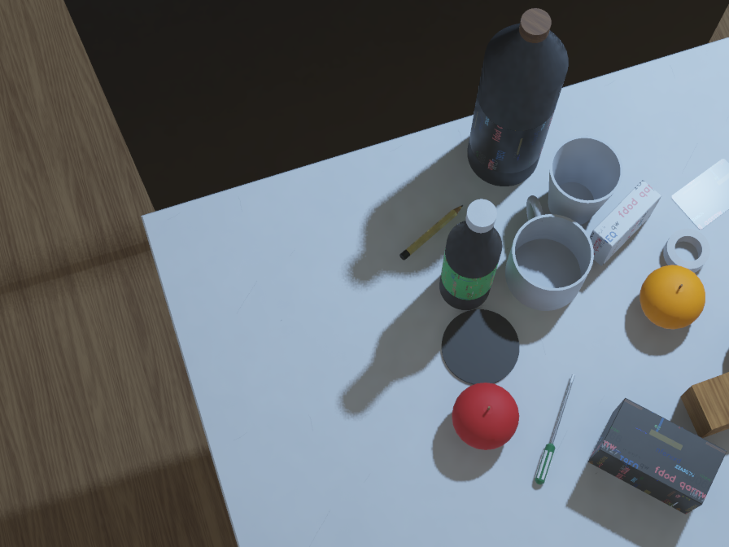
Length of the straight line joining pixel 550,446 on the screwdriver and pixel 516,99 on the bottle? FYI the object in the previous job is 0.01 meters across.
0.39 meters
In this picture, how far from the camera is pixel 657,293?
1.39 meters
